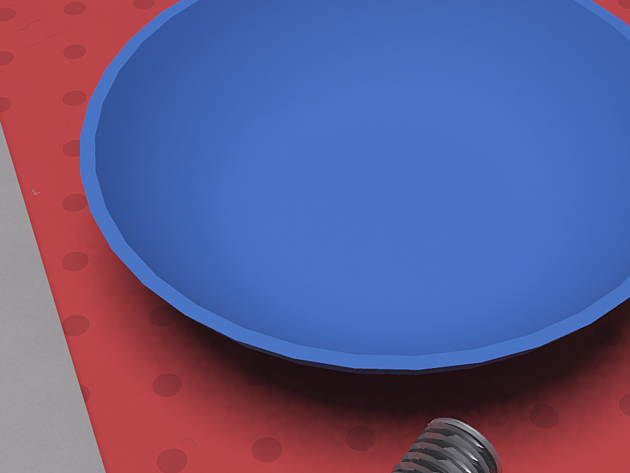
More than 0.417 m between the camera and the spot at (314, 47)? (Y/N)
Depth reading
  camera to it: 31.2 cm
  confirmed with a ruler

N.

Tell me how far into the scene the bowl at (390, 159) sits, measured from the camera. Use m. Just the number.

0.298

